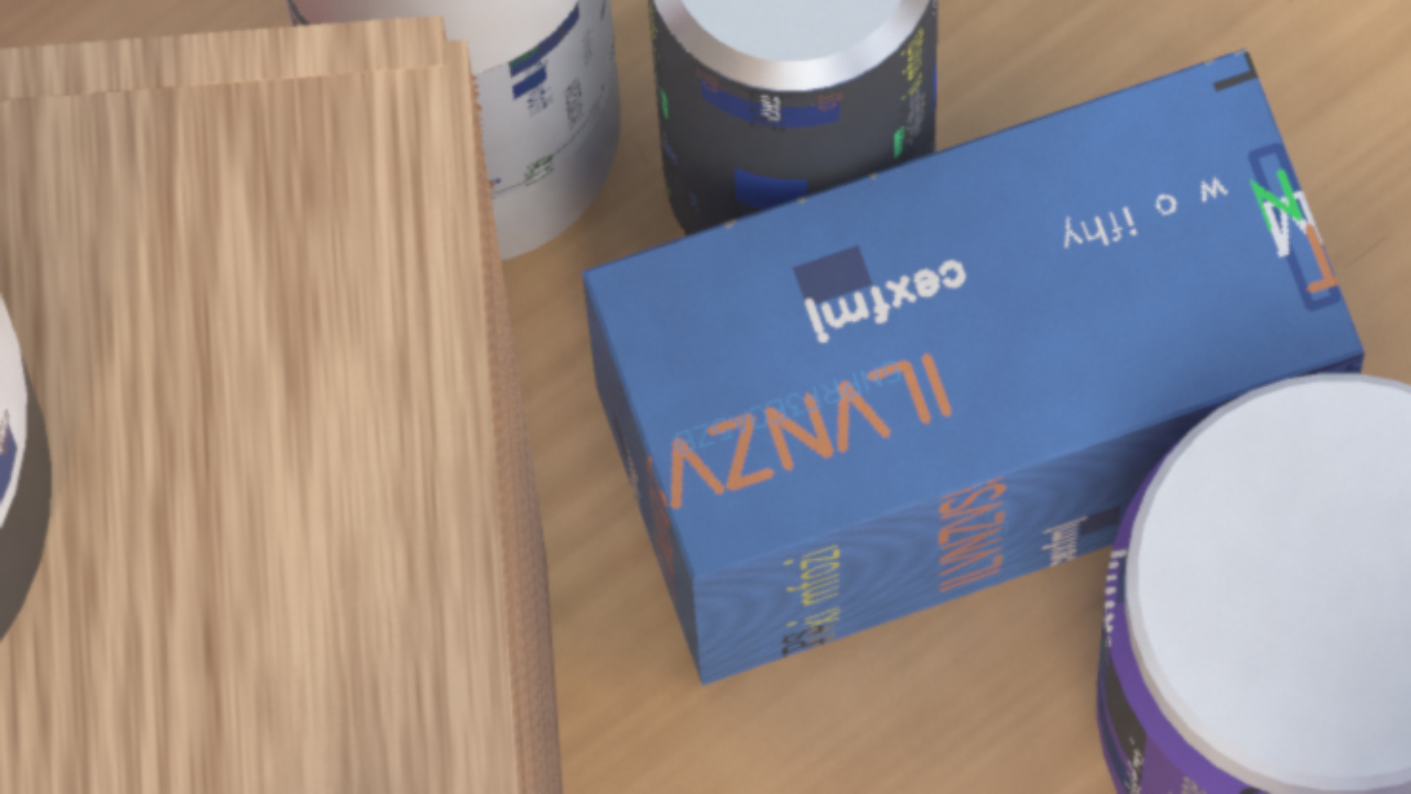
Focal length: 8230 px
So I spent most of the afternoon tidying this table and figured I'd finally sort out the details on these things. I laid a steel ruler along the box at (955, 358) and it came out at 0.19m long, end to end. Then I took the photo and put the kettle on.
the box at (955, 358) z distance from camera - 2.07m
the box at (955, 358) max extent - 0.19m
